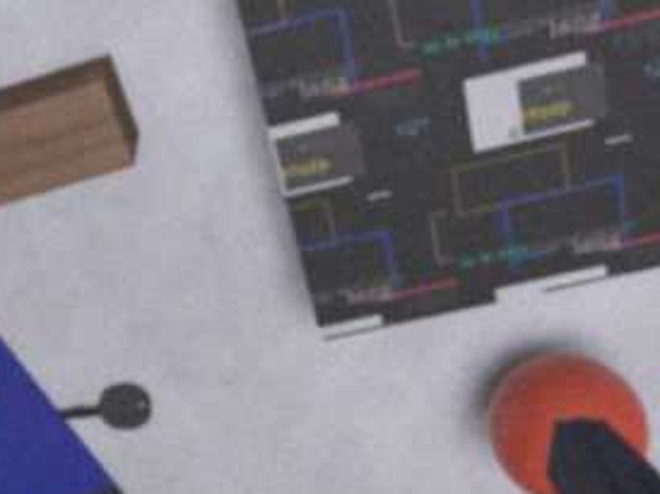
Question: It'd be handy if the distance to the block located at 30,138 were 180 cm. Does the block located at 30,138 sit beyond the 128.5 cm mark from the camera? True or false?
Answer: false

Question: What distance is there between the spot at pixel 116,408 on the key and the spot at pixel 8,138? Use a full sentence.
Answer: The Euclidean distance from the spot at pixel 116,408 on the key to the spot at pixel 8,138 measures 15.5 cm.

